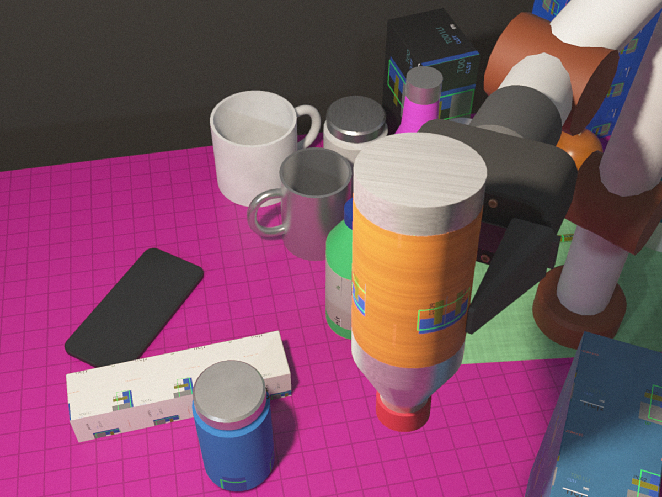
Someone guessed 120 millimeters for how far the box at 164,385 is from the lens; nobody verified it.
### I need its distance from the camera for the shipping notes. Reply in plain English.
756 millimeters or so.

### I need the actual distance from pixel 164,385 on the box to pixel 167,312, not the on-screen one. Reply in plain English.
Just about 106 millimeters.

